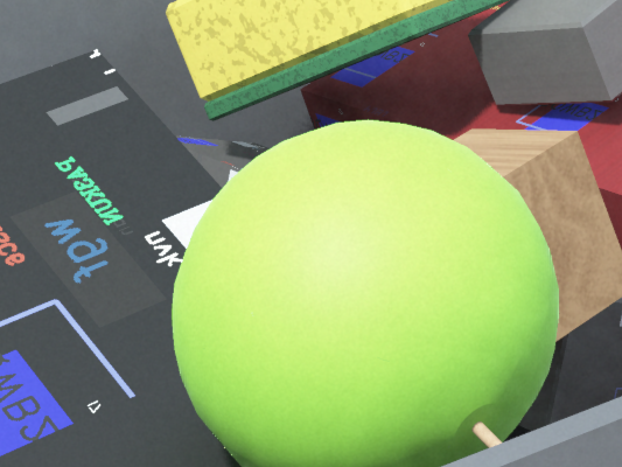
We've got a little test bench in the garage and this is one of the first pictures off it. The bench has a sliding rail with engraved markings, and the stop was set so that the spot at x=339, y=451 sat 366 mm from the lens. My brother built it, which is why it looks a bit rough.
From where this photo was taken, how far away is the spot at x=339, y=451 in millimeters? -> 366
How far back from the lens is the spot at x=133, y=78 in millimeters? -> 649
